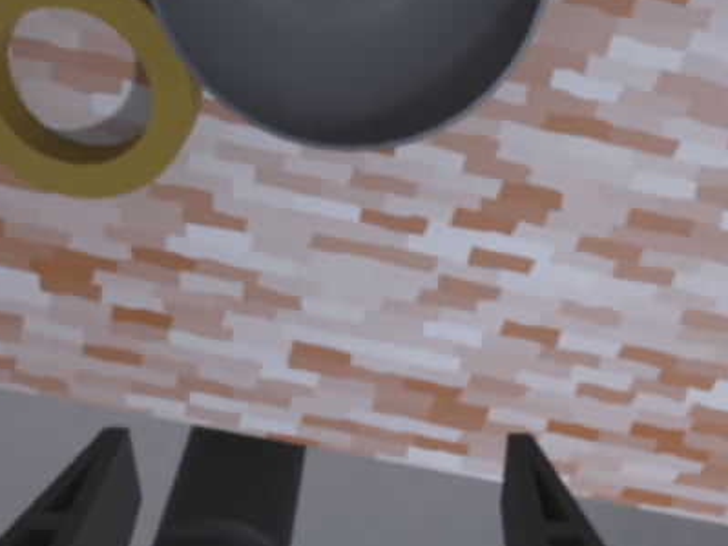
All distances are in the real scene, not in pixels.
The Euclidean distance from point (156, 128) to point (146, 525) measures 121.3 centimeters.
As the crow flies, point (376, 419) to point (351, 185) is 15.6 centimeters.
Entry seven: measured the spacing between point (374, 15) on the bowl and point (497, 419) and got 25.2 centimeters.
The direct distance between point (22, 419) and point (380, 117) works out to 115.3 centimeters.
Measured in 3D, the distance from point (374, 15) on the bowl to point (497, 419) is 25.2 centimeters.
